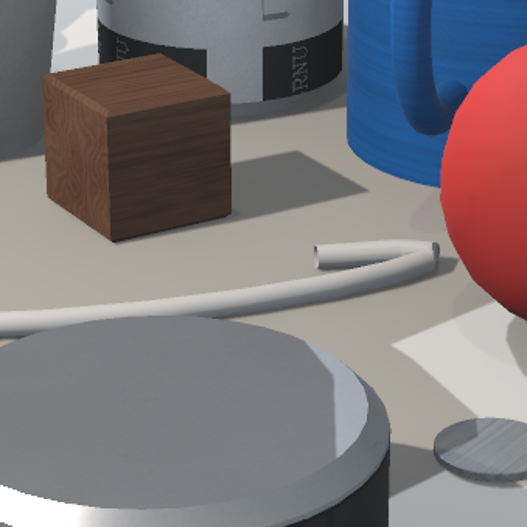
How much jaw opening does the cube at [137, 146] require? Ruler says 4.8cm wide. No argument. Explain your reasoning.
Real span ≈ 4.8 cm (given)
So the width is 4.8 cm.
